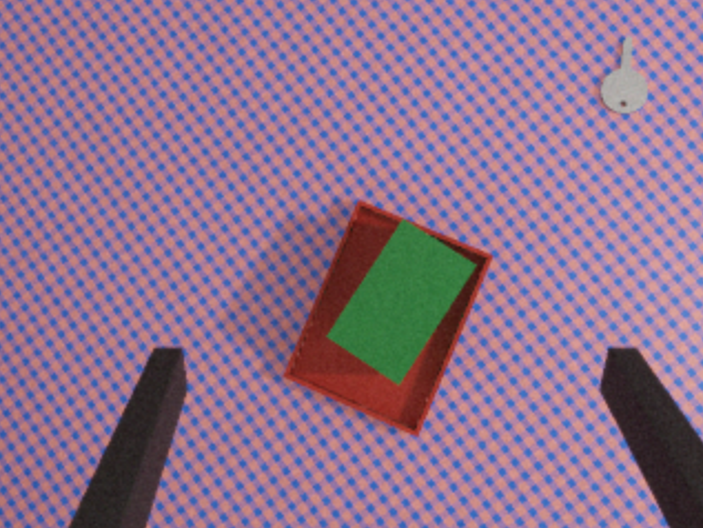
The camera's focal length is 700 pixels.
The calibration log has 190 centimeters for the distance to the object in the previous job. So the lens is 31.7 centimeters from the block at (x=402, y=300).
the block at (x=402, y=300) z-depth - 31.7 centimeters
